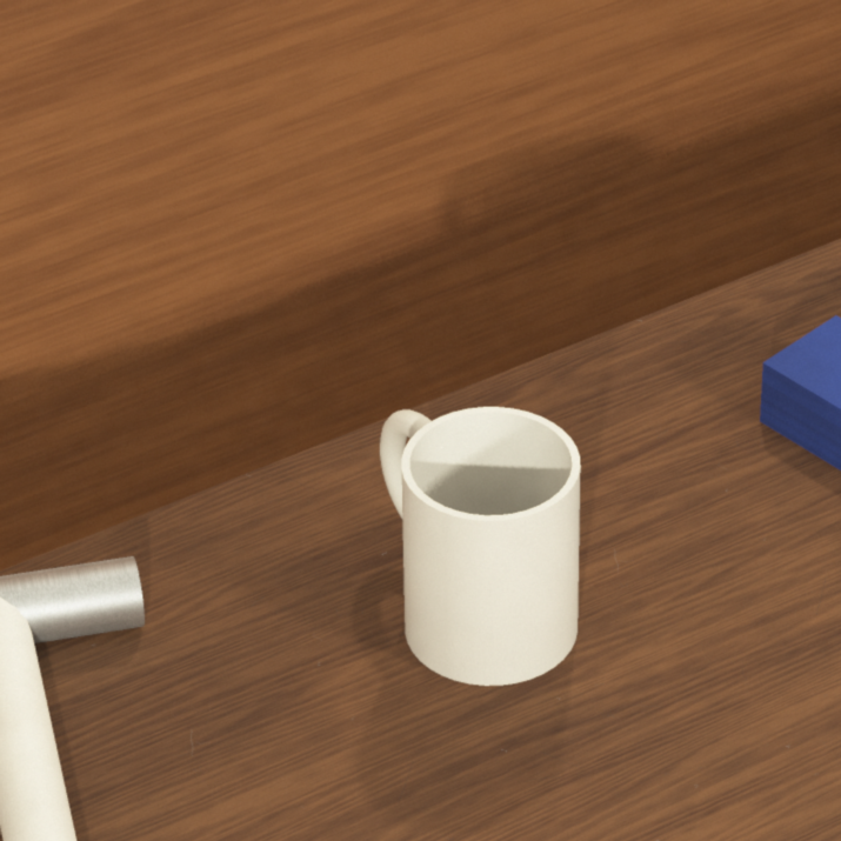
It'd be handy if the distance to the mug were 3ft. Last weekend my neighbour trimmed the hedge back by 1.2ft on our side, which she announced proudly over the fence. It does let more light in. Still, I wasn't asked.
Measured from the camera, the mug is 5ft away.
